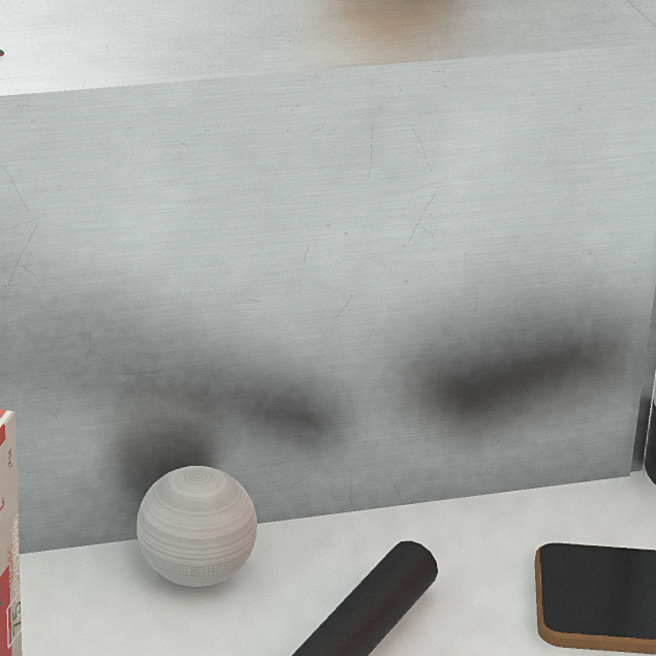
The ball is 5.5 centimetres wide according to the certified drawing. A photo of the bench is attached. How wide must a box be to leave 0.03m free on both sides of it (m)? 0.115m.
